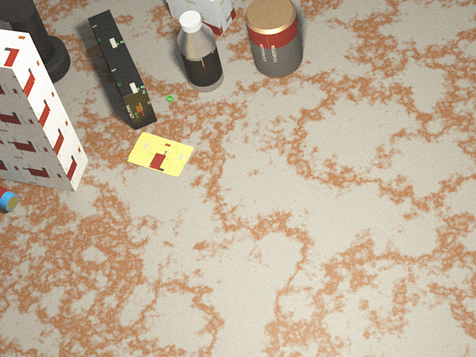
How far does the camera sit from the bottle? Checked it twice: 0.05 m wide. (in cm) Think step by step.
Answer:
Physical size = 5.0 cm (given)
Endpoints: (181, 56), (216, 46)
Size in the image = √((216 - 181)² + (56 - 46)²) = 36 px
Focal length ≈ 1130 px
Distance from the camera = focal length · physical size / size in the image = 1130 · 5.0 / 36 = 156.9 cm
